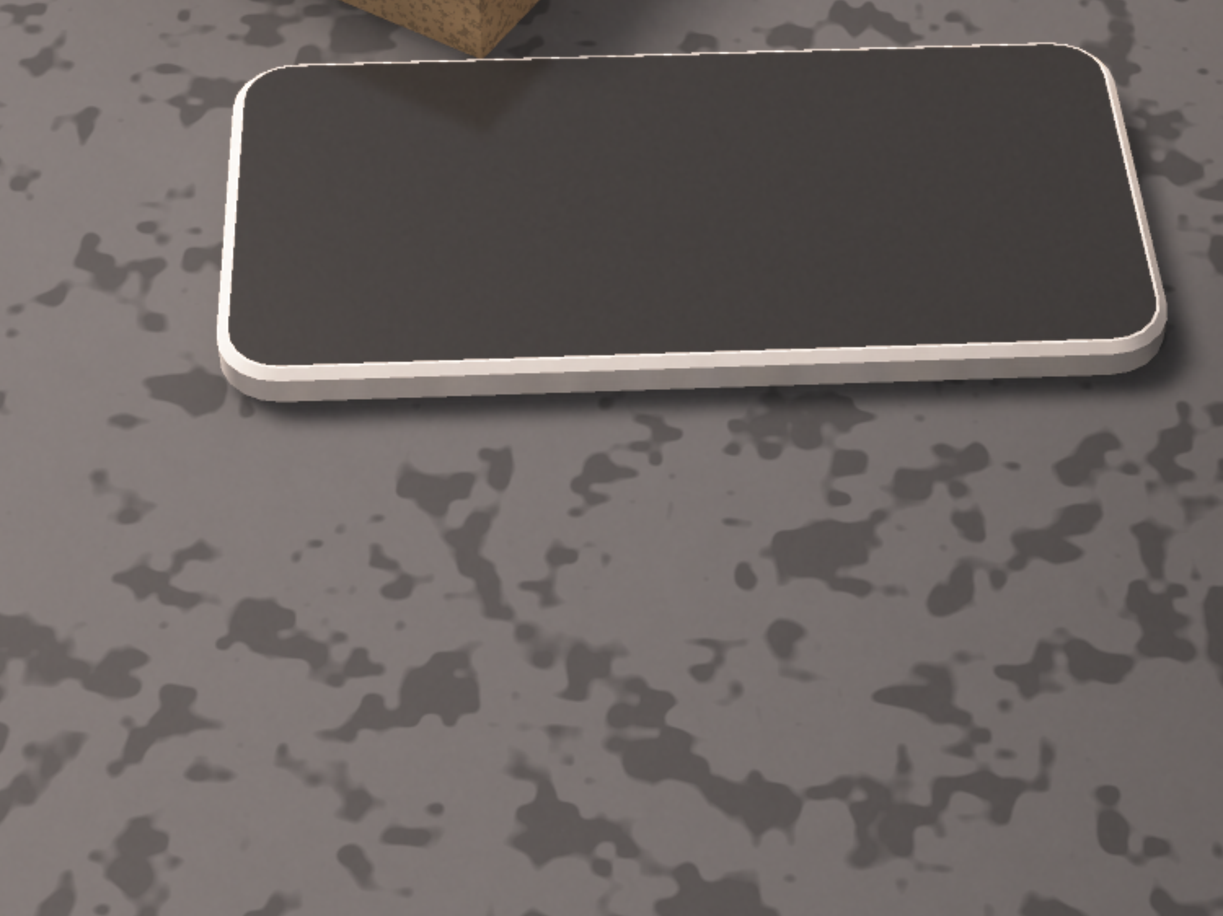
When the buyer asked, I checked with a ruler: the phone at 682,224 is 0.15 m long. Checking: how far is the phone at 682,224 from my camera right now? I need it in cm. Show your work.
Real size = 15.0 cm (given)
Opposite edges: (224, 235), (1141, 205)
Size in the image = √((1141 - 224)² + (235 - 205)²) = 917 px
Focal length ≈ 2960 px
Depth = focal length × real size / size in the image = 2960 × 15.0 / 917 = 48.4 cm
